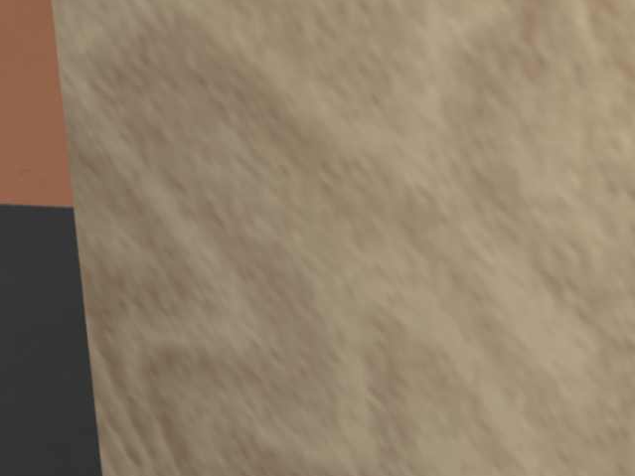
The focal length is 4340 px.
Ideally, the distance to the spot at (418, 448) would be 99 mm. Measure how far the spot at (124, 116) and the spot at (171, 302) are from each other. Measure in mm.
36 mm

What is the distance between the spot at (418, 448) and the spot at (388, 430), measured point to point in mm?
6 mm

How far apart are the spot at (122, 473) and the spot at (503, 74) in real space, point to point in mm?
187 mm

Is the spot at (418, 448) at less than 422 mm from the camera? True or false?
false

